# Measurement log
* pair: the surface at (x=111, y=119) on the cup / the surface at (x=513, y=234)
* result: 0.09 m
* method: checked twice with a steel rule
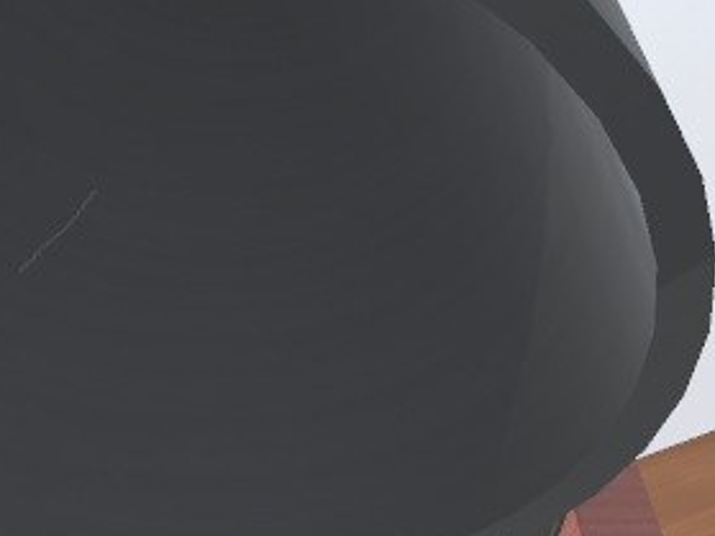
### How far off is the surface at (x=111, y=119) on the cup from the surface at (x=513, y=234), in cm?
9 cm

